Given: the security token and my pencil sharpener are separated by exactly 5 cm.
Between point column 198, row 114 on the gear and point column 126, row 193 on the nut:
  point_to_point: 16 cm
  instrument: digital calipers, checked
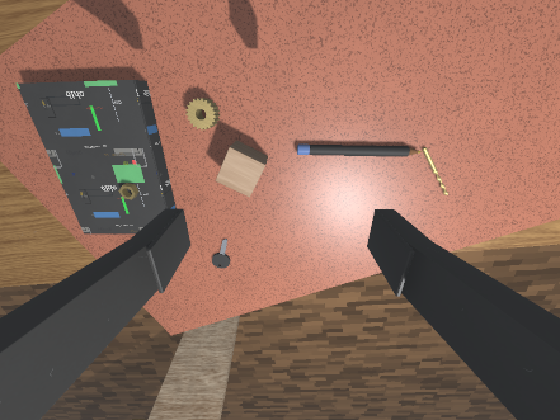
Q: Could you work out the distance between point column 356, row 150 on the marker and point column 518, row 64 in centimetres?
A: 21 cm
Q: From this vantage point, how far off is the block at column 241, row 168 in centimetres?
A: 29.1 cm
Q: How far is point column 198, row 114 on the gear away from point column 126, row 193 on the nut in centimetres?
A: 16 cm
